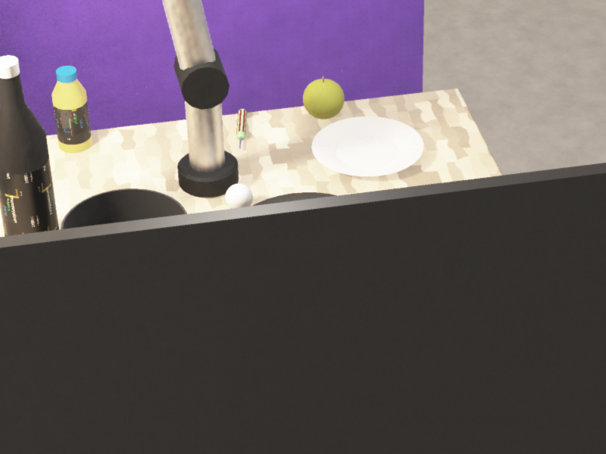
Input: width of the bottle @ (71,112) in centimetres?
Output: 5
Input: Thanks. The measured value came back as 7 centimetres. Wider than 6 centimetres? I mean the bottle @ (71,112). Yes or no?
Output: Yes
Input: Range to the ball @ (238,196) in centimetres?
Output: 319
